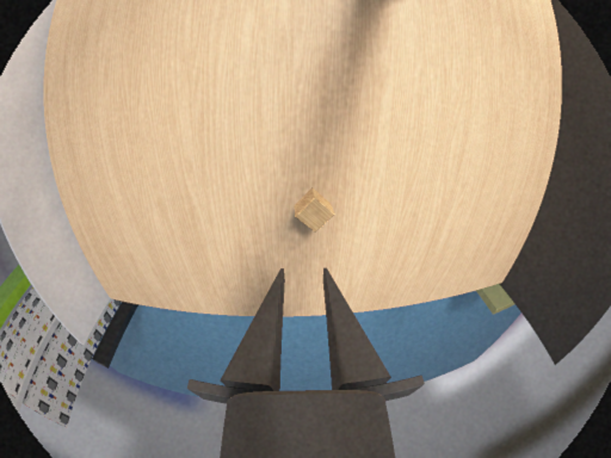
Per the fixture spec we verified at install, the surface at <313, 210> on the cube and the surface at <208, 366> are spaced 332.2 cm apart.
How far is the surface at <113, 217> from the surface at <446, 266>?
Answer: 73.3 cm
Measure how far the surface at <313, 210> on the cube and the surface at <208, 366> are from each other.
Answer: 332.2 cm
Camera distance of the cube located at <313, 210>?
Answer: 28.2 cm
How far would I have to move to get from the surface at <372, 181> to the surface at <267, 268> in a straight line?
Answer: 23.6 cm
